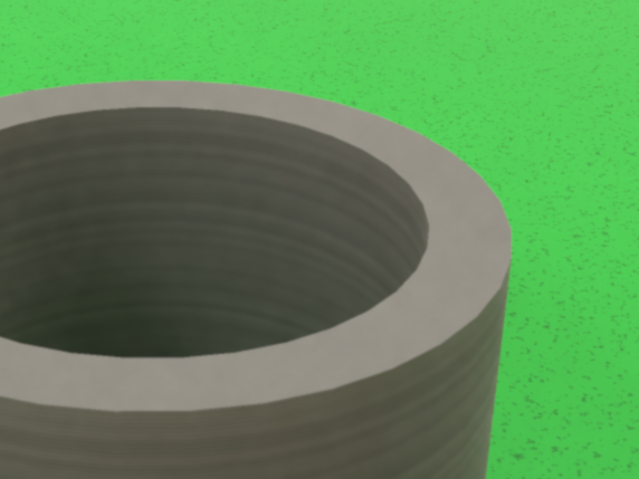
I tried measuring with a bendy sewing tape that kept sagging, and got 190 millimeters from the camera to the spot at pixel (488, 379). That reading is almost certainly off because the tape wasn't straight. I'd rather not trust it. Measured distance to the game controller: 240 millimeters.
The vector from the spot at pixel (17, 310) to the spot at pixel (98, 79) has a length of 139 millimeters.
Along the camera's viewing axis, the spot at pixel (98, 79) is 391 millimeters out.
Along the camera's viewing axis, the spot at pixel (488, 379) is 214 millimeters out.
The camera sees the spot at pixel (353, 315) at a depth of 258 millimeters.
